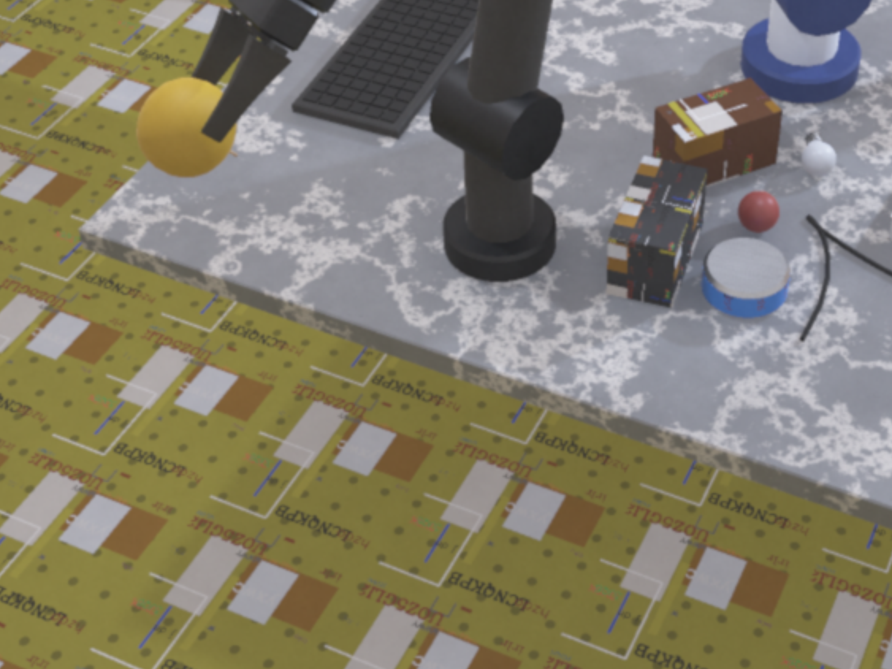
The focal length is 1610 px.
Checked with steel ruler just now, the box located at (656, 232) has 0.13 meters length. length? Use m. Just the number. 0.13
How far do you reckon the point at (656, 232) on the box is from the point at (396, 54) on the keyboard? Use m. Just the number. 0.42
